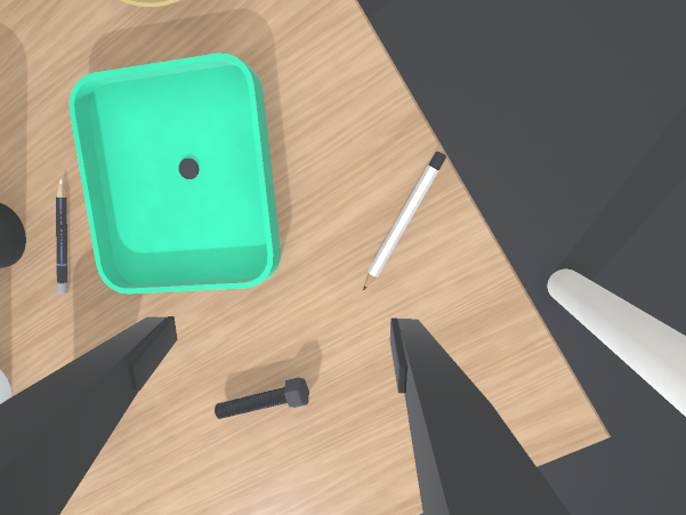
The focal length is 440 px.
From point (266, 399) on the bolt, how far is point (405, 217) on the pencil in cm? A string stretched from point (266, 399) on the bolt to point (405, 217) on the pencil would measure 22 cm.
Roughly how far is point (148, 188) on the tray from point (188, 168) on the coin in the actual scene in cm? Between point (148, 188) on the tray and point (188, 168) on the coin, the distance is 4.9 cm.
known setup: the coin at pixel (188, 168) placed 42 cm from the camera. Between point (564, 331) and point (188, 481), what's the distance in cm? The segment joining point (564, 331) and point (188, 481) has a length of 105.4 cm.
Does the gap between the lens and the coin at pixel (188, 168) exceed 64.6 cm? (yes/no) No.
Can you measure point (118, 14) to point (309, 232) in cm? A string stretched from point (118, 14) to point (309, 232) would measure 27 cm.
